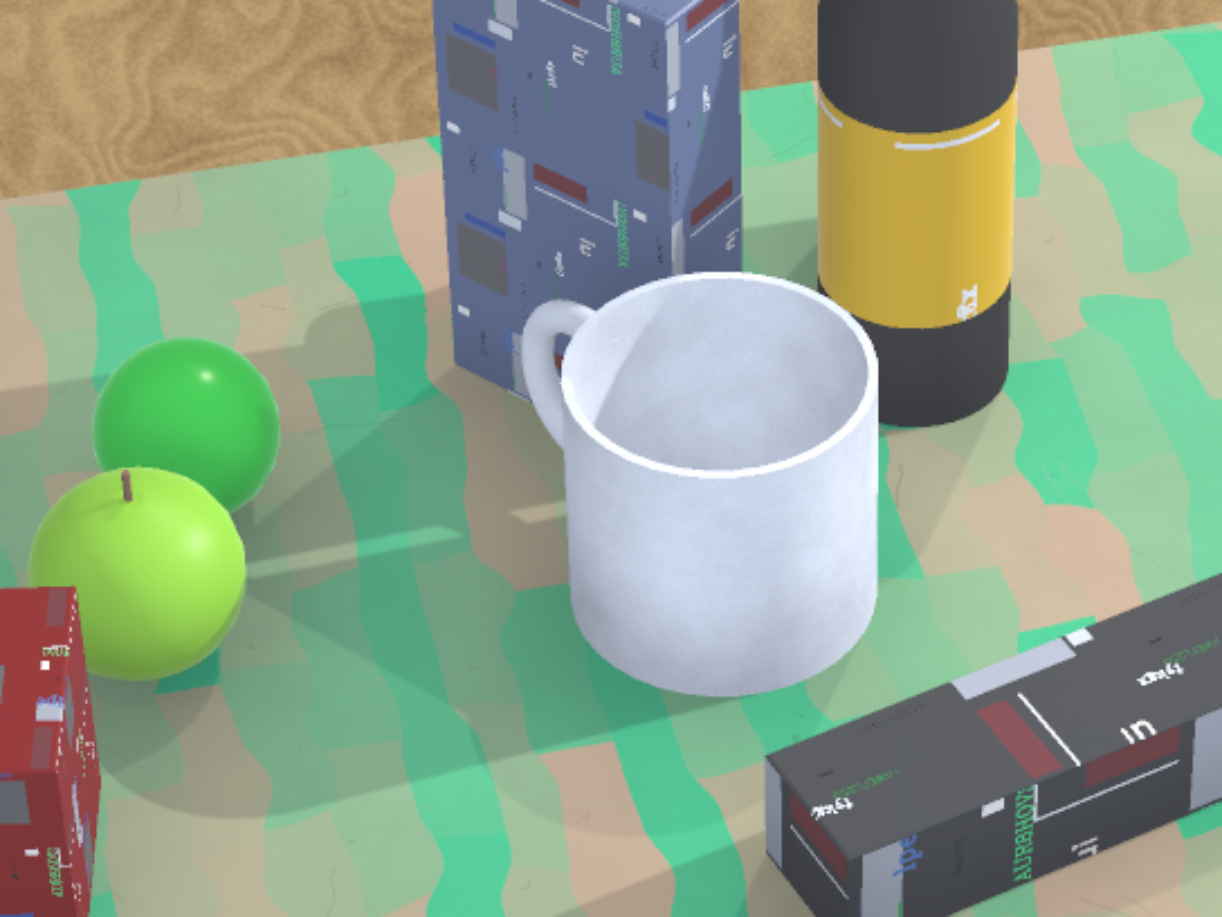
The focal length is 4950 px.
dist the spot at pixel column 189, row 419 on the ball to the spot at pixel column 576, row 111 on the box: 0.15m
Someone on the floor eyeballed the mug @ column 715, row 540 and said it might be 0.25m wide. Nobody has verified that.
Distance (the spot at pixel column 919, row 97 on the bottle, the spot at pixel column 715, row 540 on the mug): 0.15m
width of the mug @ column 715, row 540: 0.09m
